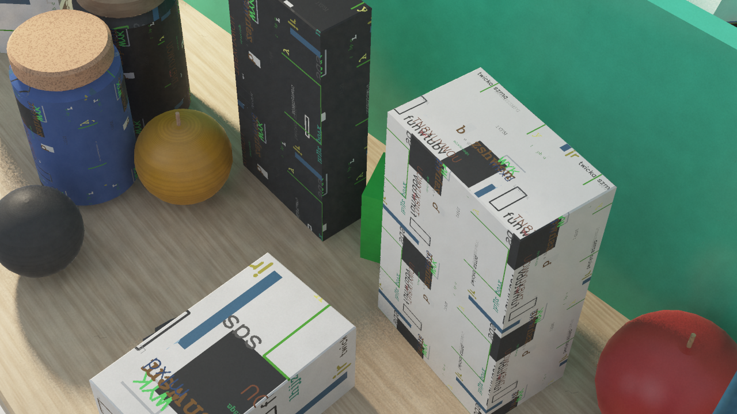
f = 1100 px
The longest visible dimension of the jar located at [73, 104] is 13 cm.
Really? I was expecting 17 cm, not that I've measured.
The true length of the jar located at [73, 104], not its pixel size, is 13 cm.
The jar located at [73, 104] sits 65 cm from the camera.
